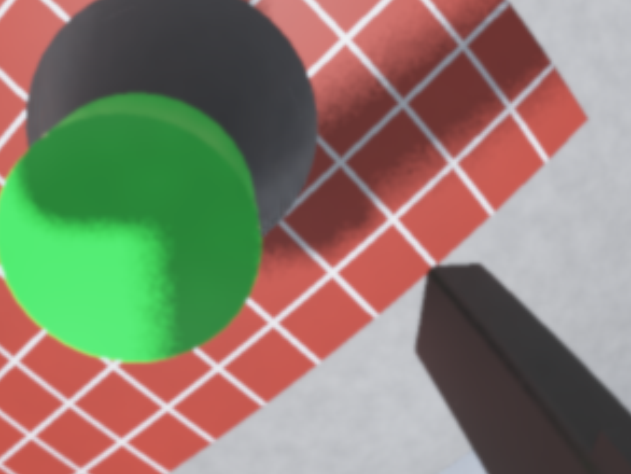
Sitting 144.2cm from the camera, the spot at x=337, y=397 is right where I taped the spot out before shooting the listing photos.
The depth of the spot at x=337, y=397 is 144.2cm.
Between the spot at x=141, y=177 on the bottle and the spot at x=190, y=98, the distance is 2.3cm.
